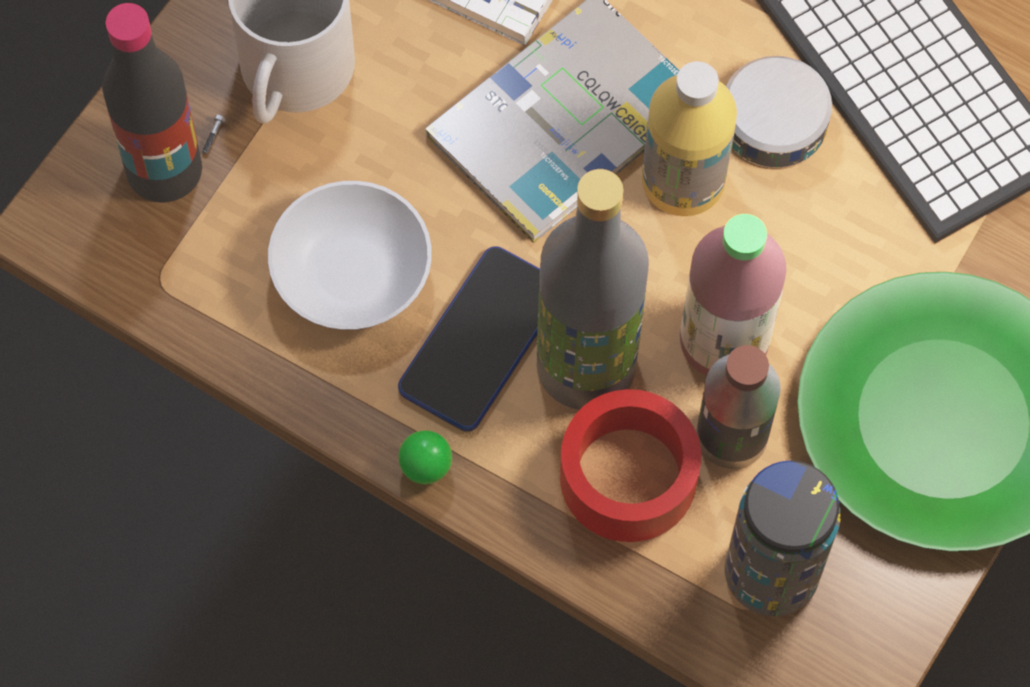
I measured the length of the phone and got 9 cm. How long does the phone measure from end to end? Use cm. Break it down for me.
True size ≈ 9.0 cm (from the question)
There's nothing to calculate: the length is 9.0 cm.
